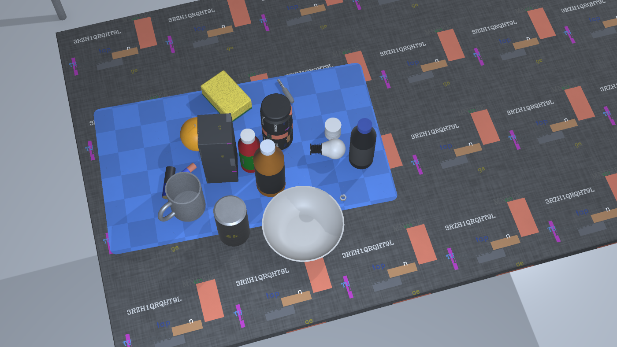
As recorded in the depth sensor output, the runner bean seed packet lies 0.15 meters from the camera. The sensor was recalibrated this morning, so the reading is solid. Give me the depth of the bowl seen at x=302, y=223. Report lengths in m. Approximately 1.88 meters.
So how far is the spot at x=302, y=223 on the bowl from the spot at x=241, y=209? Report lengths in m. Approximately 0.17 meters.
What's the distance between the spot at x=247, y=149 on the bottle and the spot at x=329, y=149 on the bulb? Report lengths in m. Approximately 0.19 meters.
